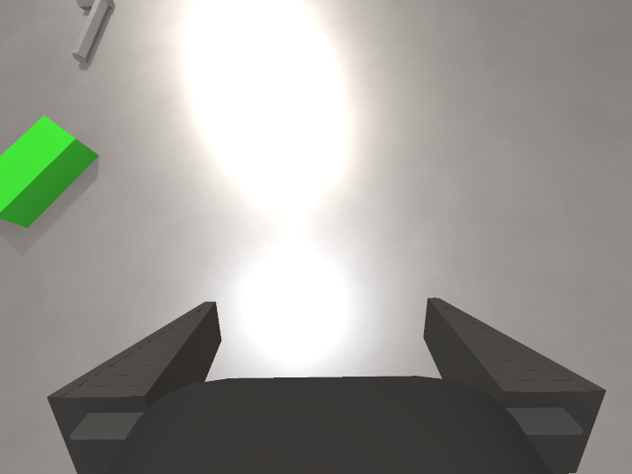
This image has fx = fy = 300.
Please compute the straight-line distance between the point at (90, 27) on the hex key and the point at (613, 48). 323 millimeters
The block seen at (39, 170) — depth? 160 millimeters
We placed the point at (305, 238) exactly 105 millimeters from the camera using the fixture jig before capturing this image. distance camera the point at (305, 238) 105 millimeters
